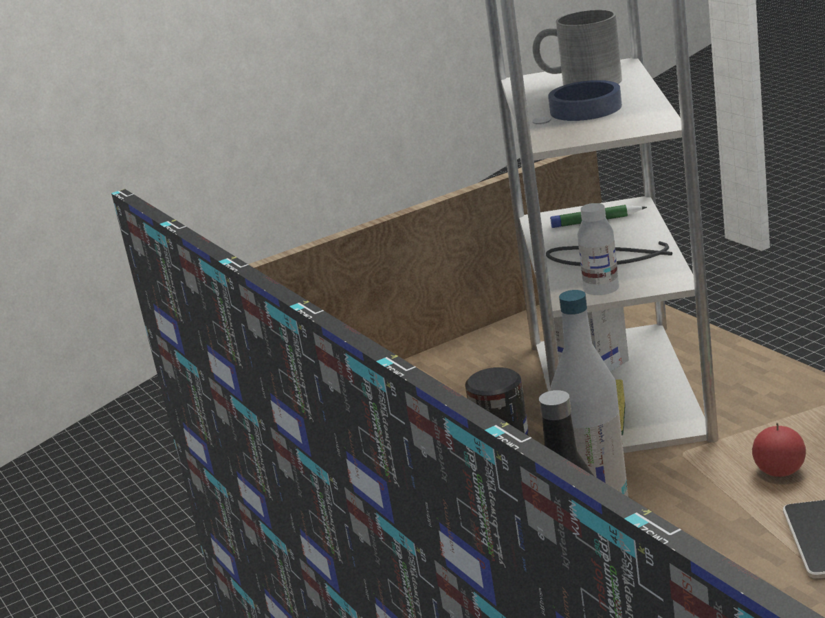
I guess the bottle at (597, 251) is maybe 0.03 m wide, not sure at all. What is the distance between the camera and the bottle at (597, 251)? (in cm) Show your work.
Real size ≈ 4.4 cm
Edges: (579, 251), (614, 247)
Apparent size = √((614 - 579)² + (251 - 247)²) = 35 px
Focal length ≈ 1440 px
Depth = focal length × real size / apparent size = 1440 × 4.4 / 35 = 181.0 cm
